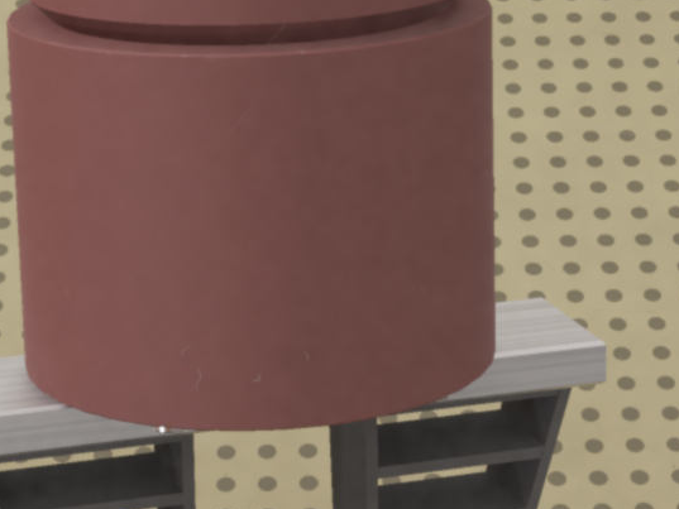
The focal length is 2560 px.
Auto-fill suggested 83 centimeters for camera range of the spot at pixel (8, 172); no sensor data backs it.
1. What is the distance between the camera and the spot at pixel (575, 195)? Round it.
Roughly 204 centimeters.
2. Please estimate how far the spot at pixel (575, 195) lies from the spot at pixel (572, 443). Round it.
Roughly 26 centimeters.
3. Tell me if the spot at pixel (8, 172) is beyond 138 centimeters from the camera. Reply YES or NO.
YES.
